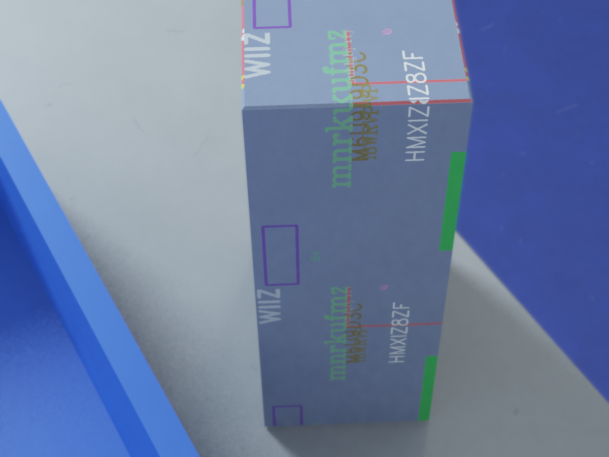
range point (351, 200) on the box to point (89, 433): 0.161 m
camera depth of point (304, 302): 0.388 m
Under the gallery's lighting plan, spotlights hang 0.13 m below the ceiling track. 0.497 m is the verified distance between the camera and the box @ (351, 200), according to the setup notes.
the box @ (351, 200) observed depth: 0.497 m
